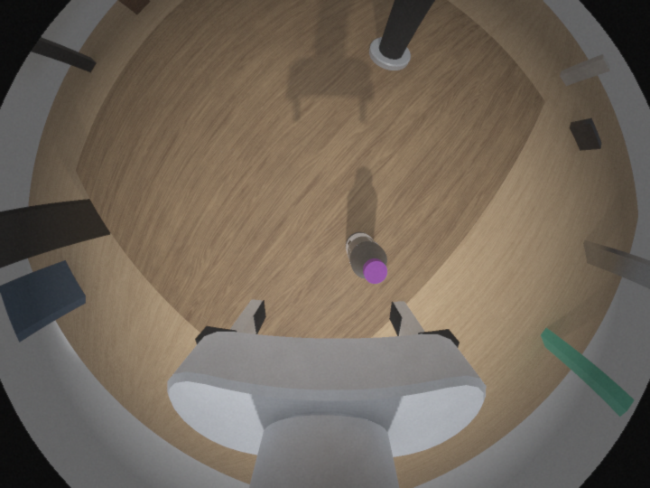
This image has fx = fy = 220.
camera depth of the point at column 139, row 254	44.5 cm.
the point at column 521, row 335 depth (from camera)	125.8 cm.
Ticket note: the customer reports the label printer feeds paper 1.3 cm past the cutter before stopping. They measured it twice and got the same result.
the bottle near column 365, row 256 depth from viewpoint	29.1 cm.
